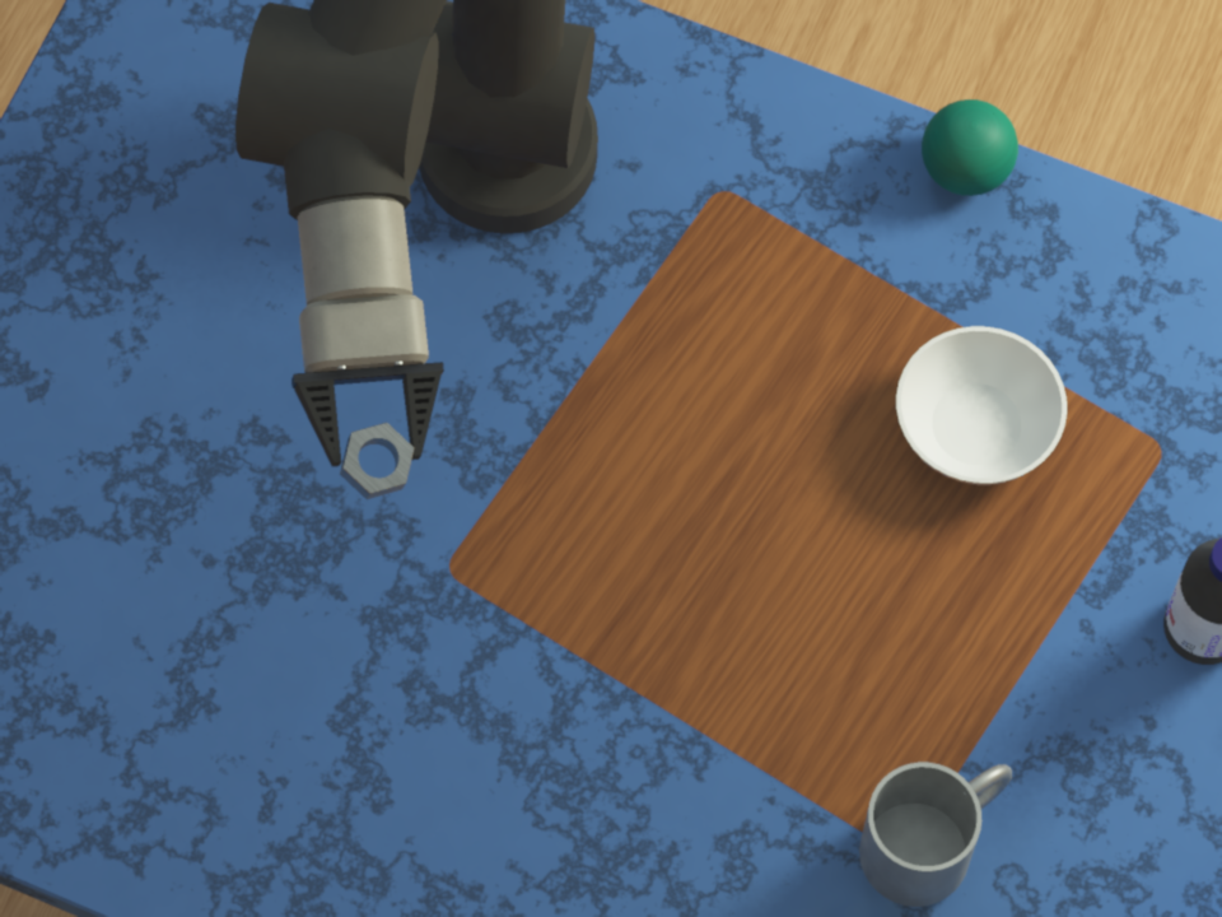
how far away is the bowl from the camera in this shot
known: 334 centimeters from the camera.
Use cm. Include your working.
Depth ~ 334.0 cm, as given
Answer: 334.0 cm
